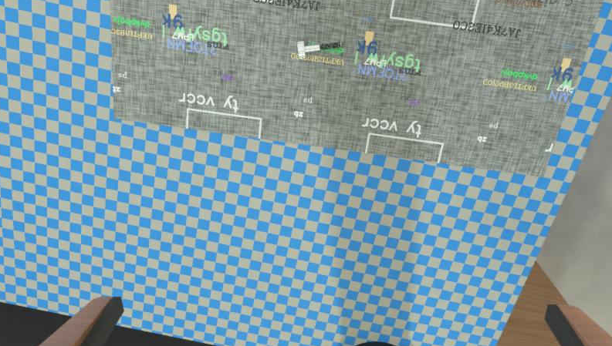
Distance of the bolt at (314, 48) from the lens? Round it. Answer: Close to 39 cm.
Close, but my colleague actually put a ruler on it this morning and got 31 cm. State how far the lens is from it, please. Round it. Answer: No need to estimate: it's 31 cm.
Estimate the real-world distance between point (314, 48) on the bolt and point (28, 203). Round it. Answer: Straight line: 27 cm.
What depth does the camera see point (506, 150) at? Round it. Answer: 34 cm.
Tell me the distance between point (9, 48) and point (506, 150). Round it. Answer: Straight line: 37 cm.
